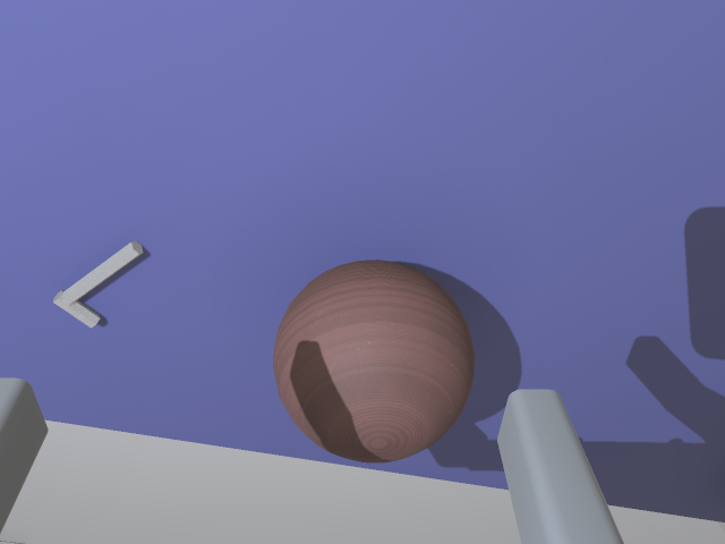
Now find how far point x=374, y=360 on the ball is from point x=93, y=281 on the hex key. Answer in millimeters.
114 mm.
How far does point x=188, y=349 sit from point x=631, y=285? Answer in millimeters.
180 mm.
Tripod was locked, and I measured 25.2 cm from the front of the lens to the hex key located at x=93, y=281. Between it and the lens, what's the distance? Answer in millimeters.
252 mm.
